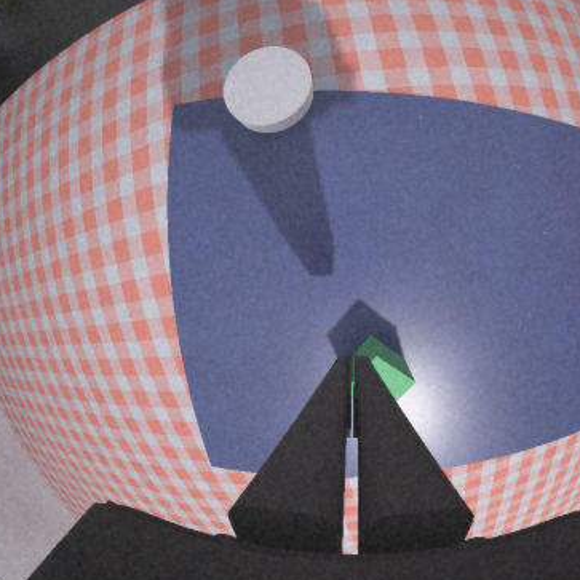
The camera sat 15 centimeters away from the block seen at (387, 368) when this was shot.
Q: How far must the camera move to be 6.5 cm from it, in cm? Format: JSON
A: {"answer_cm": 8.5}
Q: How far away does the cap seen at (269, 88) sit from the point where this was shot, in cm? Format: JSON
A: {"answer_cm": 13.7}
